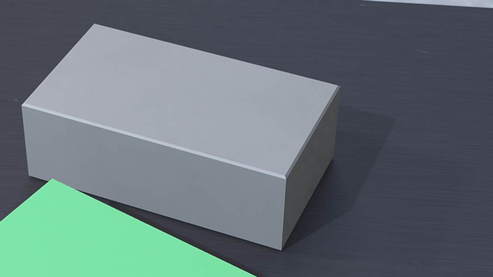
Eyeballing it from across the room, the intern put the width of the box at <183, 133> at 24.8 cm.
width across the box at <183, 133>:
6.8 cm
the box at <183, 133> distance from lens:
46 cm
